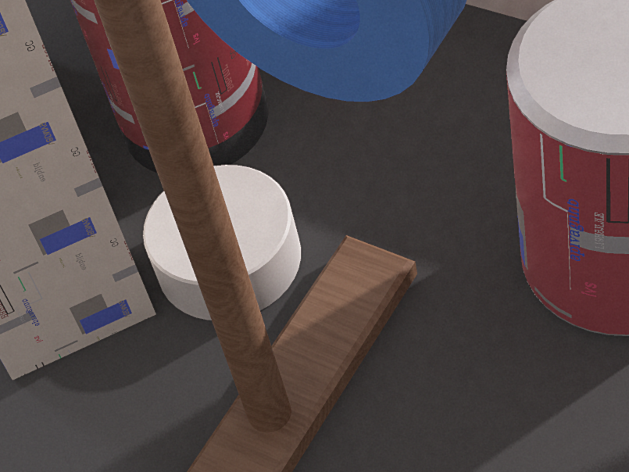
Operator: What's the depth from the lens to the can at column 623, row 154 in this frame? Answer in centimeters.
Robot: Roughly 46.7 centimeters.
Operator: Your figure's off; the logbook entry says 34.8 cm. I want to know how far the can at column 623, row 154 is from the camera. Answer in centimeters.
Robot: 34.8 centimeters.
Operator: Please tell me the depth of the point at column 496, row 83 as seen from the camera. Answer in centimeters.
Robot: Roughly 47.2 centimeters.
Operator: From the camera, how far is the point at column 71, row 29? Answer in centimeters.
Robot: Roughly 51.5 centimeters.
